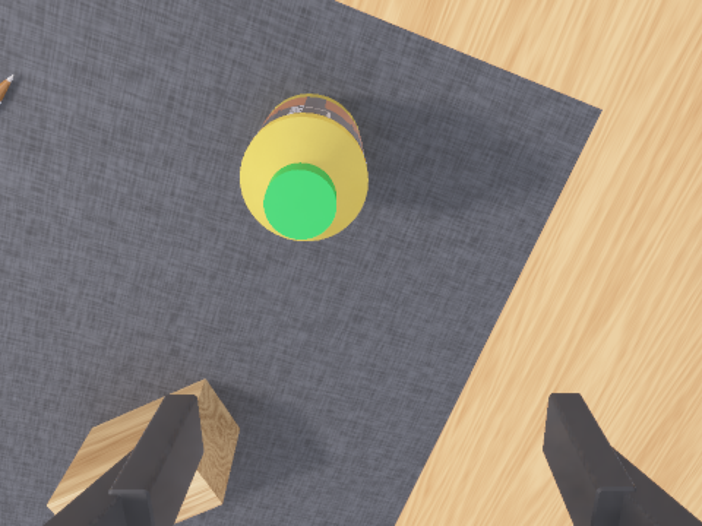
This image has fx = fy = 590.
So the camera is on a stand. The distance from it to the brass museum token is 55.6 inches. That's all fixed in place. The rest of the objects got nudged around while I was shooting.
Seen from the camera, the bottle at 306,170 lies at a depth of 9.4 inches.
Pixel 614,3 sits 13.1 inches from the camera.
